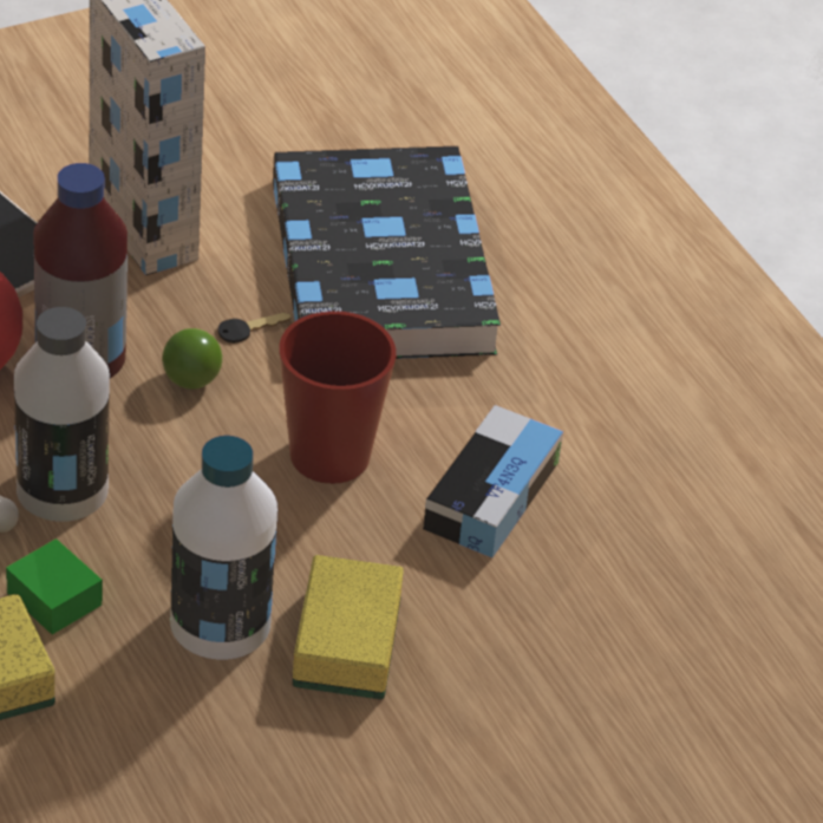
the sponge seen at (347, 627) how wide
Around 0.06 m across.
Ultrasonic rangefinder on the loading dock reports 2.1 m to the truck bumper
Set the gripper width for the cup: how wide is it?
0.06 m or so.
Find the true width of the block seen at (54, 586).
Around 0.05 m, I'd say.
